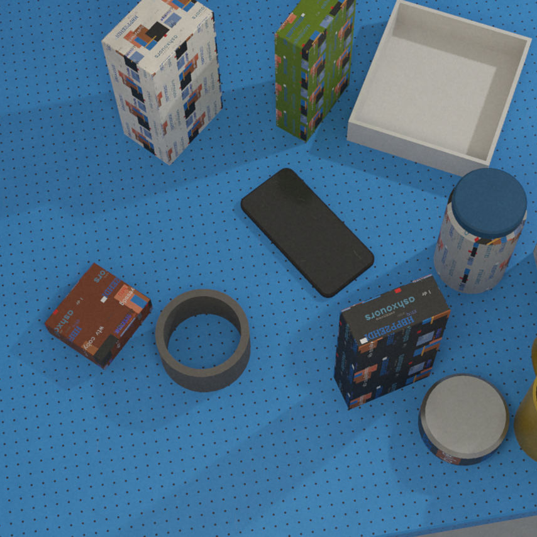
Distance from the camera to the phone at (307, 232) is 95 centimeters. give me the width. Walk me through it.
Depth ≈ 95.0 cm (from the question)
Endpoints: (283, 254), (331, 210)
Size in the image = √((331 - 283)² + (254 - 210)²) = 65 px
Focal length ≈ 1210 px
Actual size = depth · size in the image / focal length = 95.0 · 65 / 1210 = 5.1 cm
